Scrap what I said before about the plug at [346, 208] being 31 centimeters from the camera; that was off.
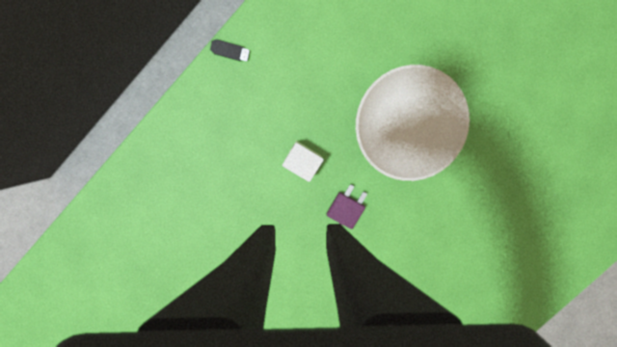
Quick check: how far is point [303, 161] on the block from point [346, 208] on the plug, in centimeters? Roughly 9.8 centimeters.
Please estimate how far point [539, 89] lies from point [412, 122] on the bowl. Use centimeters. Roughly 18.7 centimeters in a straight line.
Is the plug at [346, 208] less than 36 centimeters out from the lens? no
